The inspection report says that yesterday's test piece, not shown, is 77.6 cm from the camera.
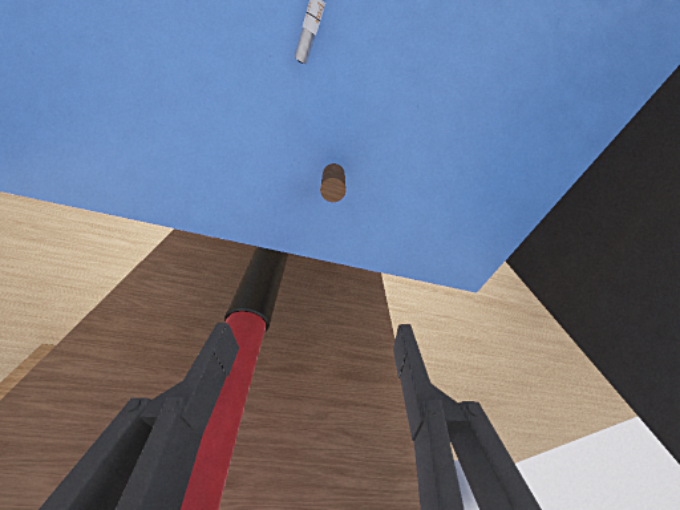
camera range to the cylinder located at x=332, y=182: 28.4 cm
